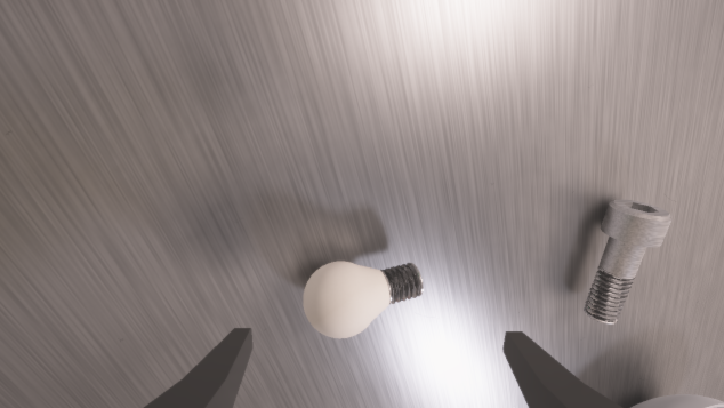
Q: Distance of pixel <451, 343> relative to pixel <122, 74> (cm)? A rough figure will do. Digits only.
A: 21
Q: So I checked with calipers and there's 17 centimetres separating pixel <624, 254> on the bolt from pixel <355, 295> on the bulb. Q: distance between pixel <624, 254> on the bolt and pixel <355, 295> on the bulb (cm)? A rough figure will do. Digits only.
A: 17
